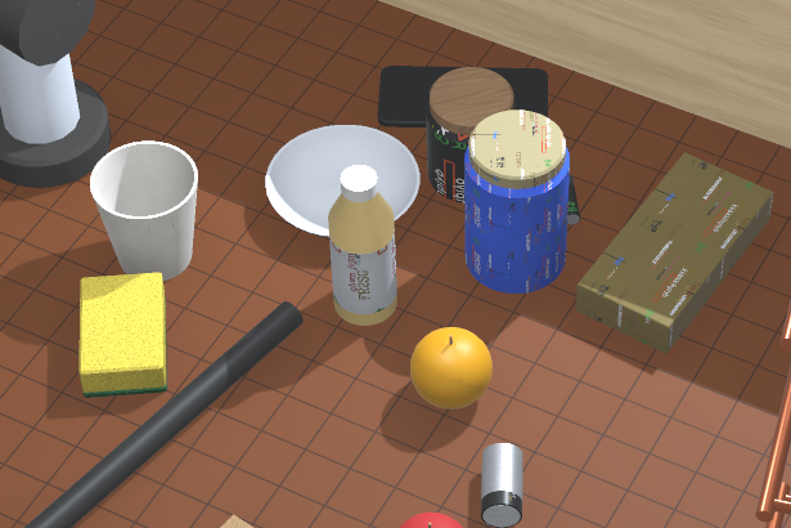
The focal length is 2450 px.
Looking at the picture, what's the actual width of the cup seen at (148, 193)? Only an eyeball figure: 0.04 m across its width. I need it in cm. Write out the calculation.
Depth ≈ 205.7 cm
Opposite edges: (97, 205), (194, 213)
Size in the image = √((194 - 97)² + (213 - 205)²) = 97 px
True size = depth · size in the image / focal length = 205.7 · 97 / 2450 = 8.1 cm
